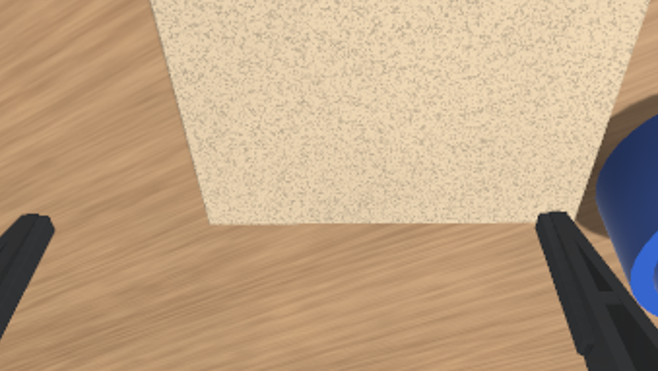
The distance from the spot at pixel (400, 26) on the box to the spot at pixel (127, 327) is 261 mm.
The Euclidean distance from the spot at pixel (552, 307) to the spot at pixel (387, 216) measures 142 mm.
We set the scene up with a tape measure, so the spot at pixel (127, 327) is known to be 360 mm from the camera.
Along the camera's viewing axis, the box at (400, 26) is 188 mm out.
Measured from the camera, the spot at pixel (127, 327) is 360 mm away.
